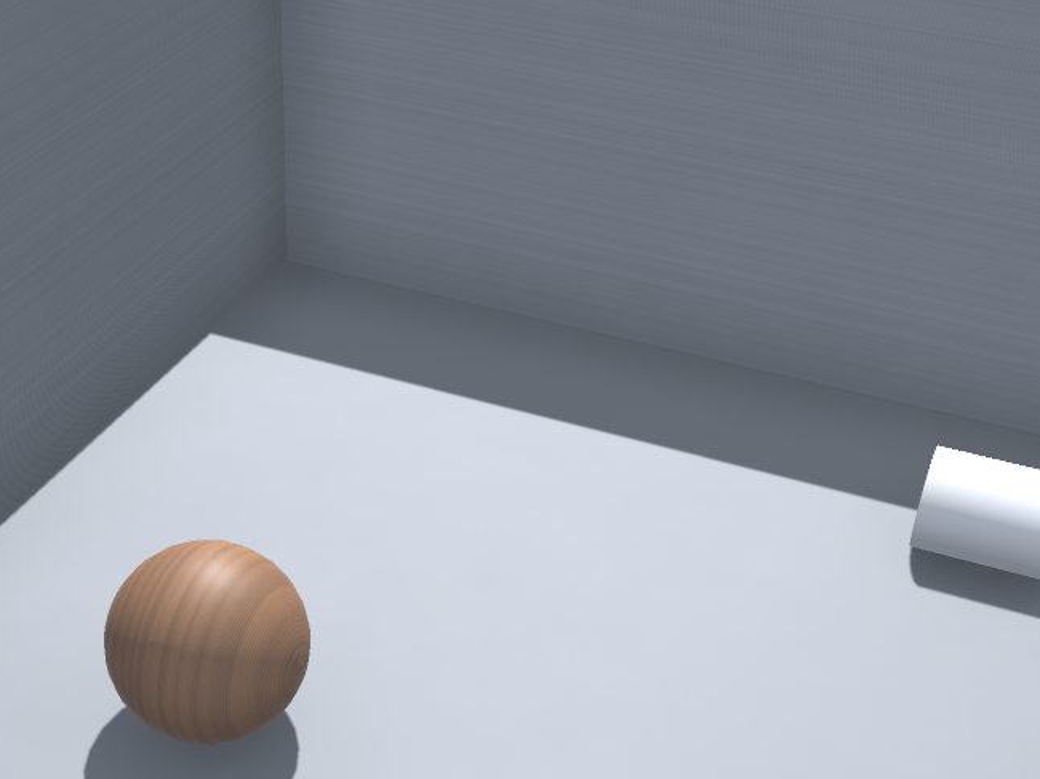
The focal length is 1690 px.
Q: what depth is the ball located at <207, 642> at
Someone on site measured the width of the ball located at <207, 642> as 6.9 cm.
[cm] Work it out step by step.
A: True span = 6.9 cm (from the question)
Edge pixels: (115, 688), (299, 596)
Span in pixels = √((299 − 115)² + (688 − 596)²) = 206 px
Distance from the camera = focal length × true span ÷ span in pixels = 1690 × 6.9 ÷ 206 = 56.6 cm
